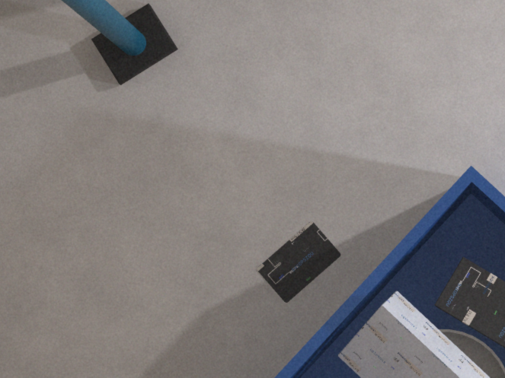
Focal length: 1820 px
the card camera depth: 2.12 meters.
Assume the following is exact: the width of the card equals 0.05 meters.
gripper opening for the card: 0.05 meters.
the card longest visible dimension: 0.08 meters.
